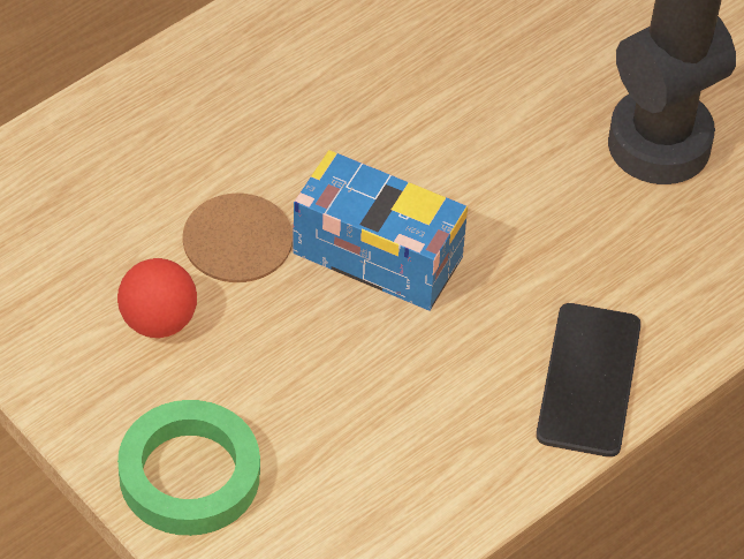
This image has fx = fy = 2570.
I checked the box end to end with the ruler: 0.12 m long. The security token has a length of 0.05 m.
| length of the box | 0.12 m |
